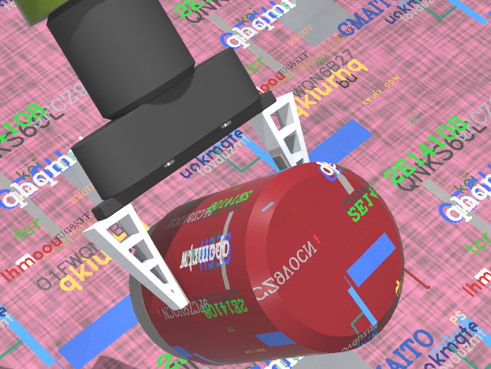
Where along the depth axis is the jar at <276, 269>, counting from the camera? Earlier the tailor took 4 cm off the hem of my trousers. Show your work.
Physical size ≈ 7.5 cm
Edges: (255, 179), (276, 359)
Size in pixels = √((276 - 255)² + (359 - 179)²) = 181 px
Focal length ≈ 1340 px
Depth = focal length × physical size / size in pixels = 1340 × 7.5 / 181 = 55.5 cm
